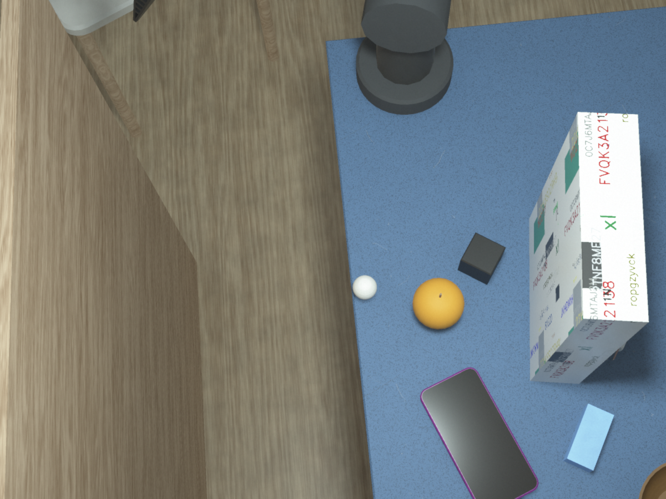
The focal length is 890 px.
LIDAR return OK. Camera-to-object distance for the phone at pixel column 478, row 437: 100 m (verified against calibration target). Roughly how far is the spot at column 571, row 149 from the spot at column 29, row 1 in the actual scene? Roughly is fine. roughly 62 cm
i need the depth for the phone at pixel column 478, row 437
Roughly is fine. About 101 cm, going by the photo. Is 100 m a typo?
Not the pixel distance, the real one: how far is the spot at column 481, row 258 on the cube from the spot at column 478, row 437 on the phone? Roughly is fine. roughly 21 cm
